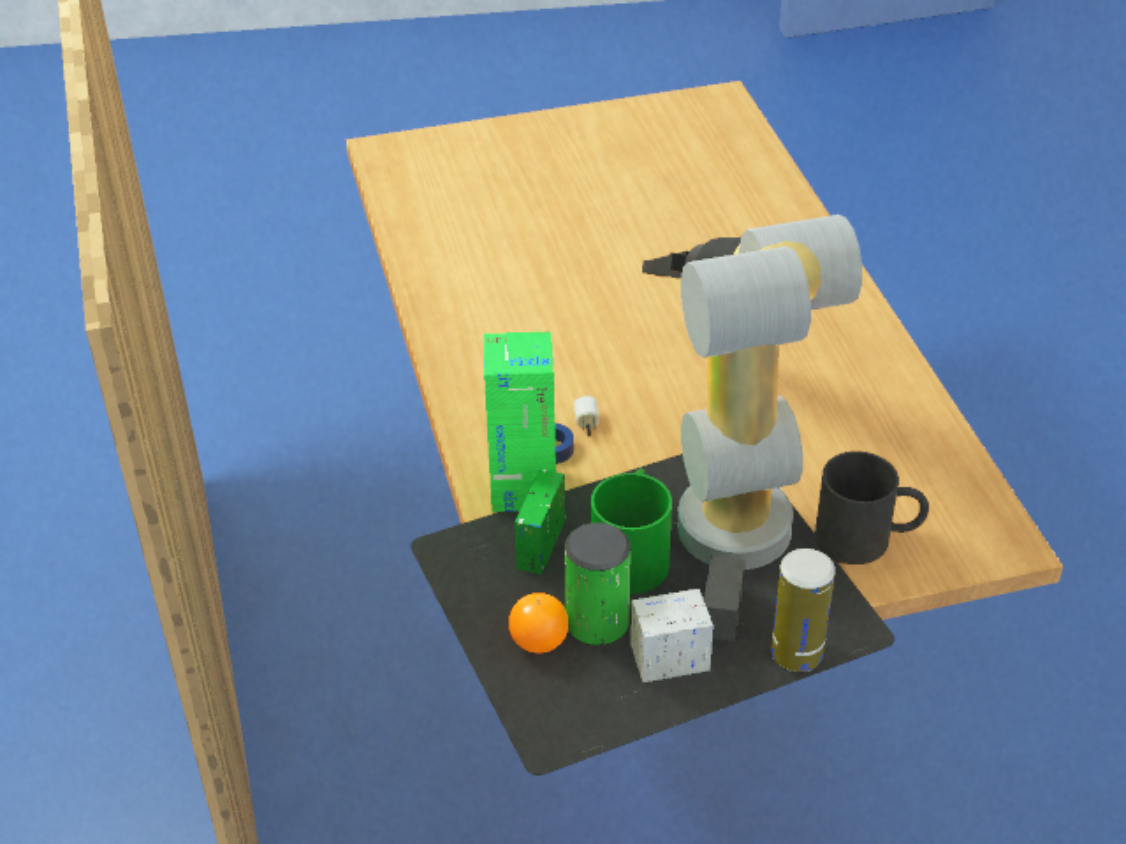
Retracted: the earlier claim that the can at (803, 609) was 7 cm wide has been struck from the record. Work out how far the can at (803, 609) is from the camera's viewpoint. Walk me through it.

True size ~ 5.0 cm
Endpoints: (776, 606), (827, 613)
Apparent size = sqrt((827 - 776)**2 + (613 - 606)**2) = 51 px
Focal length ~ 1690 px
Distance from the camera = focal length * true size / apparent size = 1690 * 5.0 / 51 = 165.7 cm
